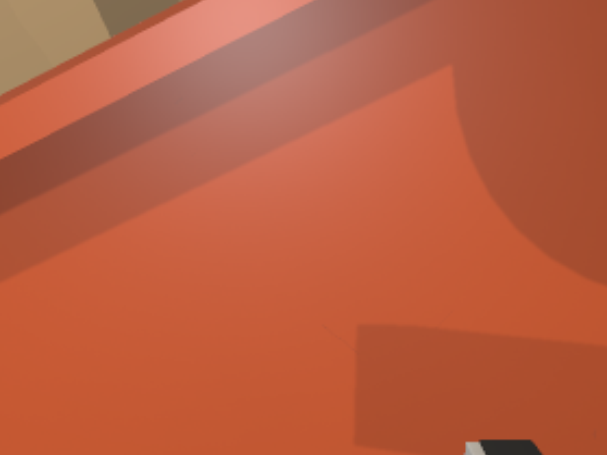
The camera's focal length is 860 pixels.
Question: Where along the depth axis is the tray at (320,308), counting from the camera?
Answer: 15.4 centimetres

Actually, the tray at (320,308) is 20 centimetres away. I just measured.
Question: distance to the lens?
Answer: 20 centimetres

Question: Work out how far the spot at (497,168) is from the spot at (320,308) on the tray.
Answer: 5 centimetres

